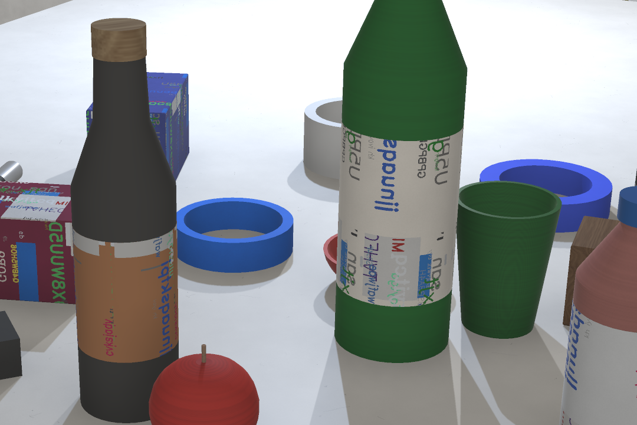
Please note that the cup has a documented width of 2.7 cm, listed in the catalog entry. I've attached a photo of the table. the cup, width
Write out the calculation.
True span ≈ 2.7 cm (your figure)
So the width is 2.7 cm.
